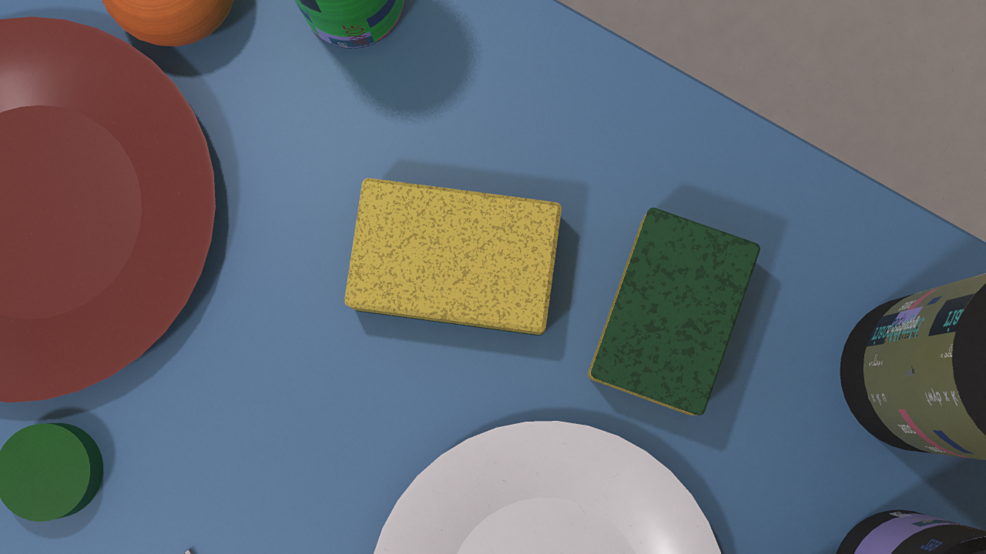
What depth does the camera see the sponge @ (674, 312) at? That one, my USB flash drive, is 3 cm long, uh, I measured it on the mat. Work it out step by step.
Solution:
True span: about 8.6 cm
Endpoints: (644, 398), (704, 225)
Span in pixels = sqrt((704 - 644)^2 + (398 - 225)^2) = 183 px
Focal length: about 1150 px
Distance = focal length * true span / span in pixels = 1150 * 8.6 / 183 = 54.0 cm
